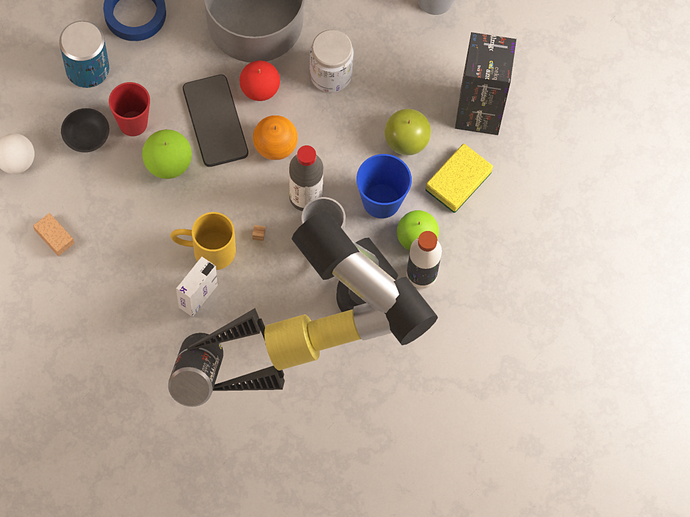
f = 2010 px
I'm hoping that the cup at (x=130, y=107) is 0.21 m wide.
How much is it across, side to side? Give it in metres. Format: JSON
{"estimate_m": 0.07}
